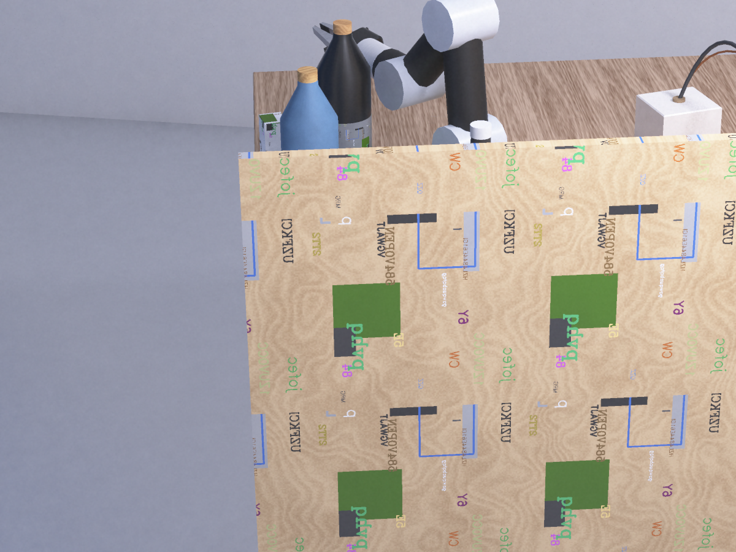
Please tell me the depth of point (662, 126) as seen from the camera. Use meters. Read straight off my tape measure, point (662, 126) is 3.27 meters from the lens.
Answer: 3.27 meters
